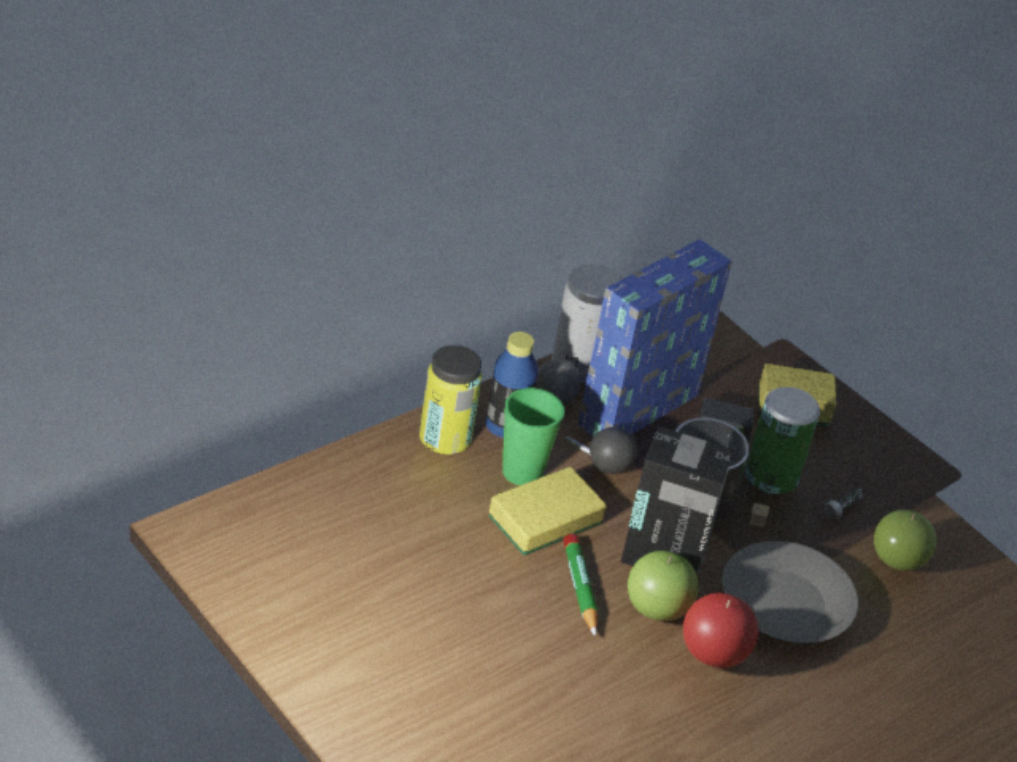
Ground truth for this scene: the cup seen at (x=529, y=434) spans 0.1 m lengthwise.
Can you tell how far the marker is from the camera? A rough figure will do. 2.1 m from the camera.
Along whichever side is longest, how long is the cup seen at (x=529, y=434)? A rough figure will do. It's 0.1 m long.
